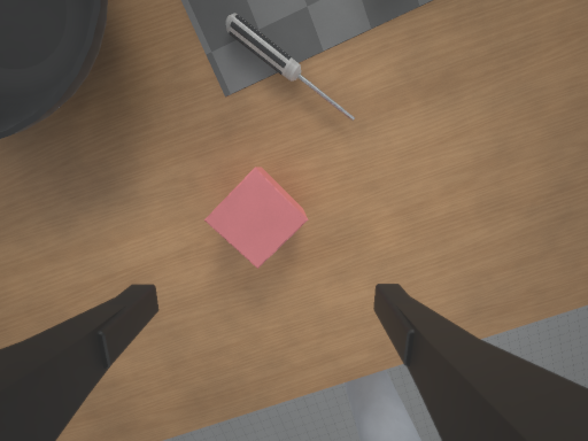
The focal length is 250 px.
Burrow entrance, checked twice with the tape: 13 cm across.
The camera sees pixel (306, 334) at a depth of 22.3 cm.
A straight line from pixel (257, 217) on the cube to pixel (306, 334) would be 12.8 cm long.
